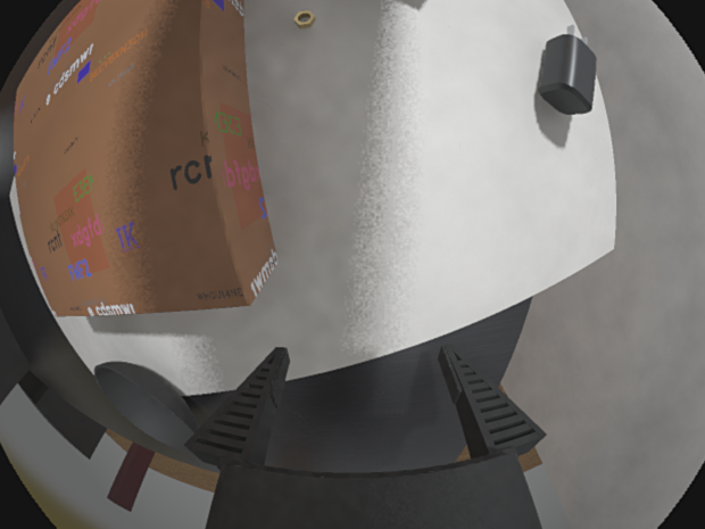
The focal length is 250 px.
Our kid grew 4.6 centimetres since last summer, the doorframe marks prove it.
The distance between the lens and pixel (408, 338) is 16.2 centimetres.
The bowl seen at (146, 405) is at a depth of 19.6 centimetres.
